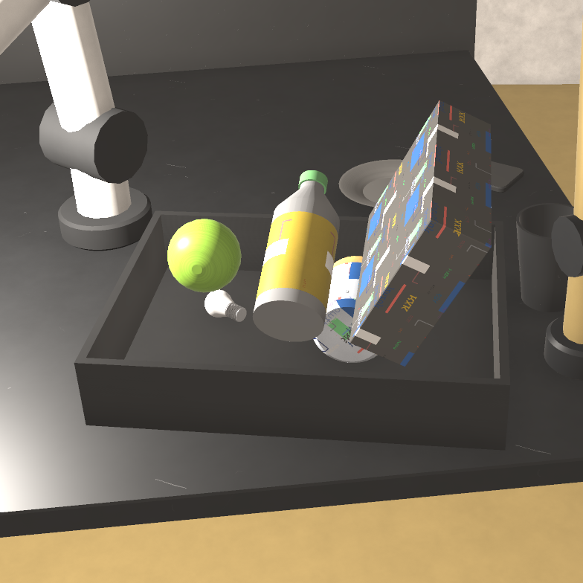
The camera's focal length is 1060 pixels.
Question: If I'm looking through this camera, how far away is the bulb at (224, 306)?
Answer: Approximately 115.6 cm.

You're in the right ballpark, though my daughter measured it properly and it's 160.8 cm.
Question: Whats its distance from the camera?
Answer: 160.8 cm.

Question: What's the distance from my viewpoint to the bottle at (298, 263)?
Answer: Approximately 142.7 cm.

